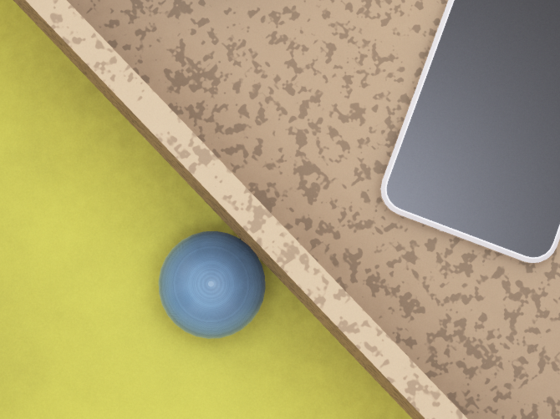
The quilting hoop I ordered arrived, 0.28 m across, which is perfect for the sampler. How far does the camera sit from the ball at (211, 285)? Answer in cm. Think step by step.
True size ≈ 3.9 cm
Edges: (159, 285), (264, 285)
Size in the image = 264 − 159 = 105 px
Focal length ≈ 1880 px
Distance from the camera = focal length × true size / size in the image = 1880 × 3.9 / 105 = 69.8 cm
